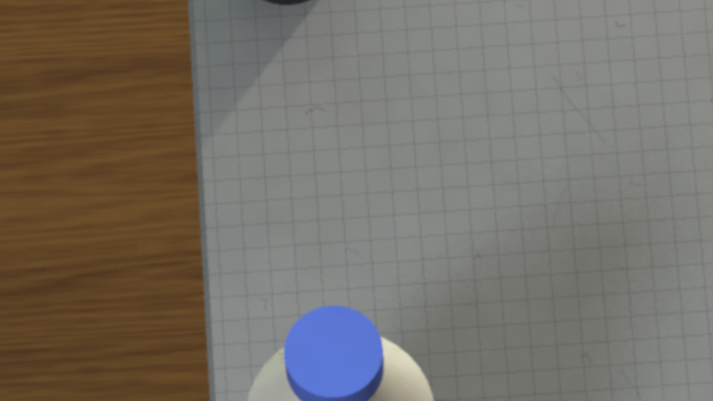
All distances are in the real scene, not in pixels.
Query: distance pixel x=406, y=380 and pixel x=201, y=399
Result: 3.7 feet.
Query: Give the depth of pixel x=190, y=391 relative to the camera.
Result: 9.7 feet.
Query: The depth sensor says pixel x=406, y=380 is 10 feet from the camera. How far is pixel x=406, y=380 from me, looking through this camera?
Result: 10 feet.
